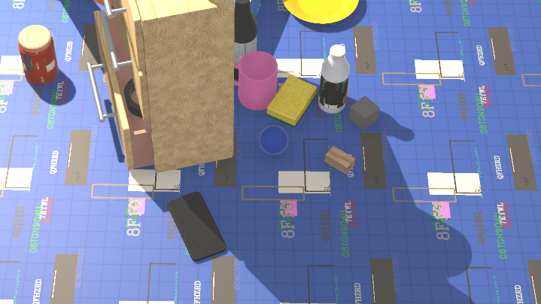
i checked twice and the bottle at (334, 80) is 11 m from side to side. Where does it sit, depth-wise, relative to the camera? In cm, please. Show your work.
11 m can't be right, so I'll go by the picture.
Actual span: about 5.5 cm
Edges: (320, 77), (348, 80)
Span in the image = sqrt((348 - 320)^2 + (80 - 77)^2) = 28 px
Focal length: about 1140 px
Depth = focal length * actual span / span in the image = 1140 * 5.5 / 28 = 223.9 cm
